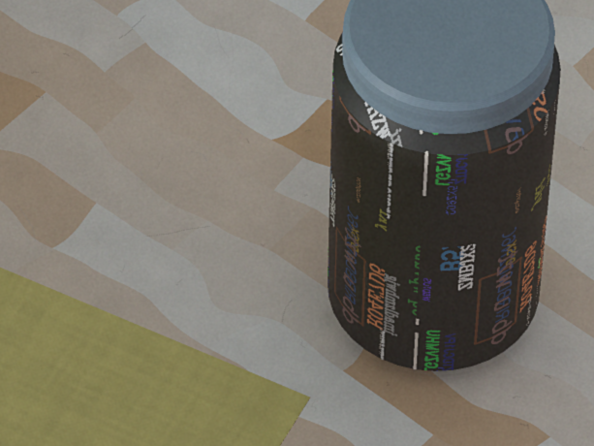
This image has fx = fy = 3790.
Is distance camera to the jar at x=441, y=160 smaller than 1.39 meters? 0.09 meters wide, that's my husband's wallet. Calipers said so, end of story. yes
